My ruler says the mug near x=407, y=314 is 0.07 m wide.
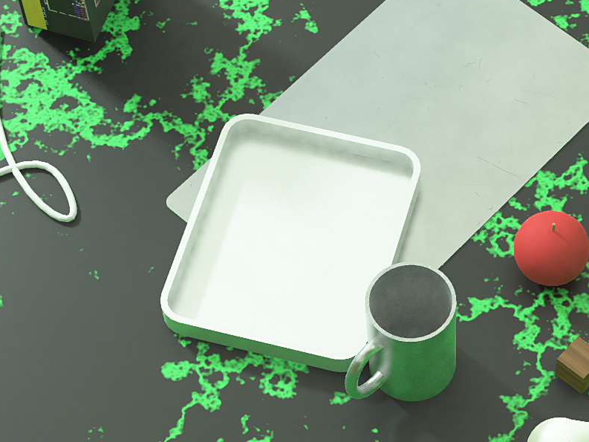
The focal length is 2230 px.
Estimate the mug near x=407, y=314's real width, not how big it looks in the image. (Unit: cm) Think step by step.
Real size = 7.0 cm, as given
So the width is 7.0 cm.
